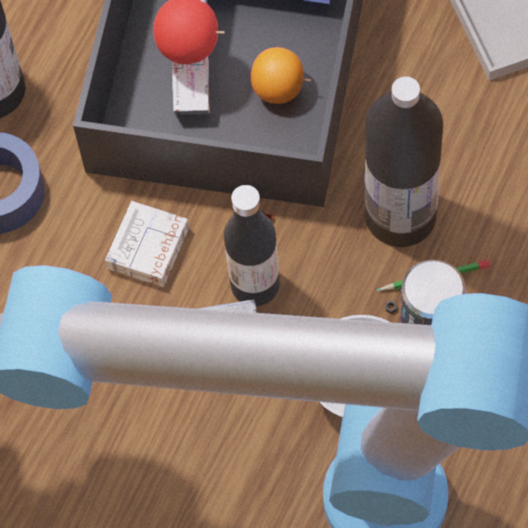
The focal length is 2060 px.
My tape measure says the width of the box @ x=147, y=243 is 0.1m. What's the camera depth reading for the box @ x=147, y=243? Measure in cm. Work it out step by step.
Physical size ~ 10.0 cm (from the question)
Endpoints: (118, 231), (176, 256)
Size in the image = sqrt((176 - 118)**2 + (256 - 231)**2) = 63 px
Depth = focal length * physical size / size in the image = 2060 * 10.0 / 63 = 327.0 cm
